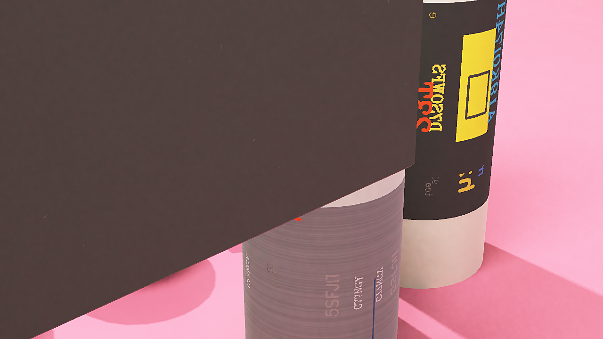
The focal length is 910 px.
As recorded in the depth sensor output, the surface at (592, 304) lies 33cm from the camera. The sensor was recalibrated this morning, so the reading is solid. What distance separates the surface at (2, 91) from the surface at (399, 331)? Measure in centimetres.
Approximately 21cm.
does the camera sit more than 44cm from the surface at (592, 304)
Nope.
